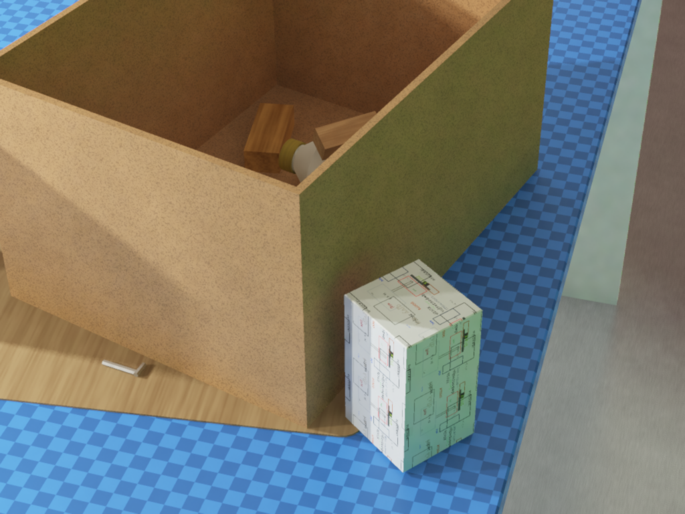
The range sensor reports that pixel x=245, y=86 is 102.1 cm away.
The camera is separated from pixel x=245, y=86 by 102.1 cm.
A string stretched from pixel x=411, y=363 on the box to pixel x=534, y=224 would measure 24.9 cm.
